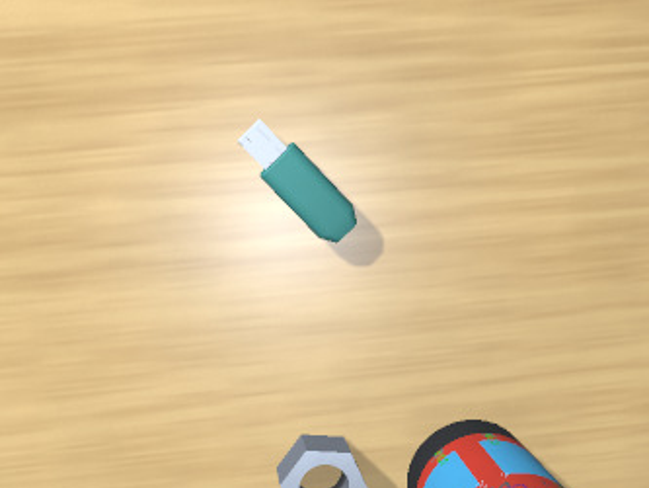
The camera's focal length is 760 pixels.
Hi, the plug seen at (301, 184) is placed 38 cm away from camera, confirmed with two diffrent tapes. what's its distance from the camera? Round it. 38 cm
